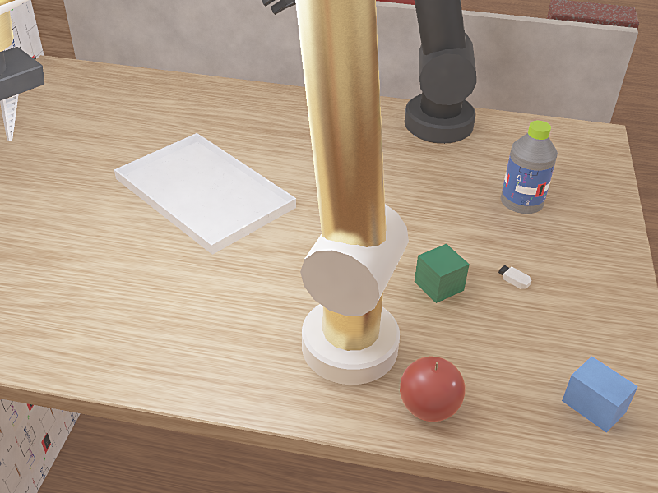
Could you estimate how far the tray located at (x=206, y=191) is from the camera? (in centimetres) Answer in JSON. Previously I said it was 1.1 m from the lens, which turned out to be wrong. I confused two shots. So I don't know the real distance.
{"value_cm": 114}
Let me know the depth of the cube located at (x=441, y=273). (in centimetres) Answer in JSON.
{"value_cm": 95}
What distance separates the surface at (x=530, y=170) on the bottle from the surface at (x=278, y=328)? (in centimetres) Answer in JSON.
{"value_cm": 43.3}
